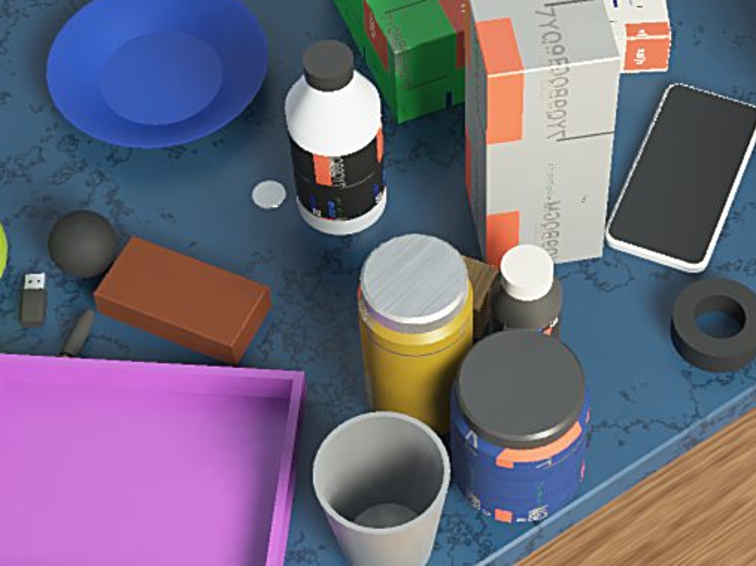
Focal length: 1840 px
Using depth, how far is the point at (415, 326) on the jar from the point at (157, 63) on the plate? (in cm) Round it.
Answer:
37 cm.
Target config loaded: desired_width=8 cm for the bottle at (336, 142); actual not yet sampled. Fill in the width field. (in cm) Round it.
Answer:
6 cm.
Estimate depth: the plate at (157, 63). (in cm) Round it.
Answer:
126 cm.
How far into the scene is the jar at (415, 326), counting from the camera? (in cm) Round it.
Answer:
99 cm.
